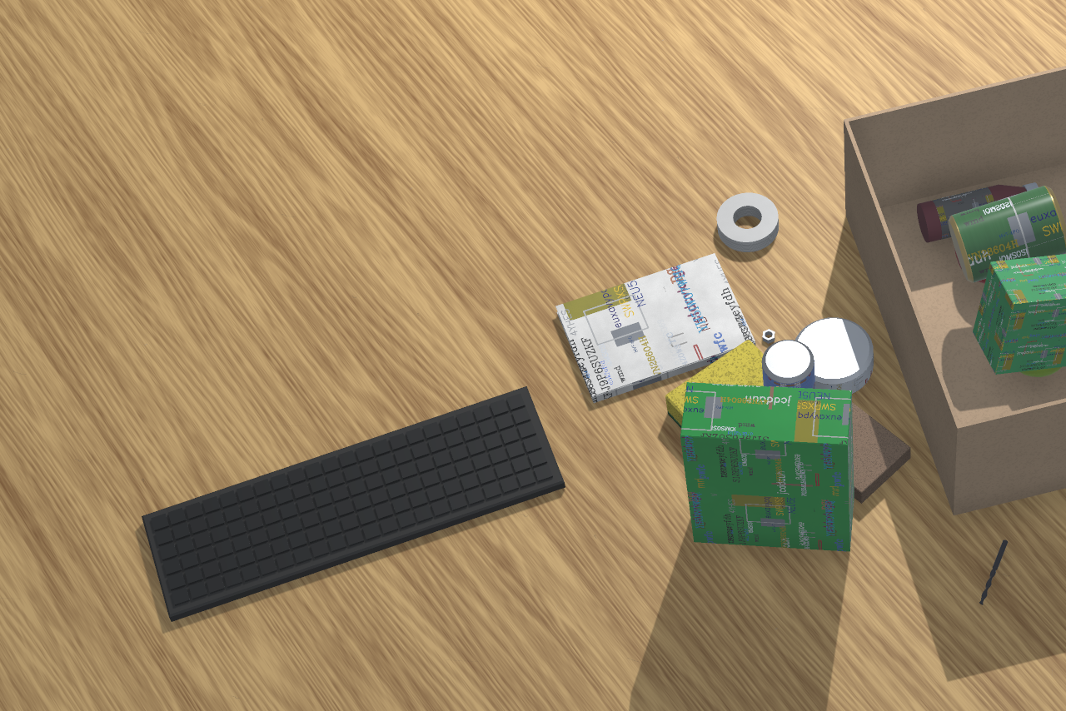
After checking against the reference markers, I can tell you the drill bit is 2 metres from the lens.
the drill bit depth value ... 2 metres
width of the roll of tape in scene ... 0.05 metres
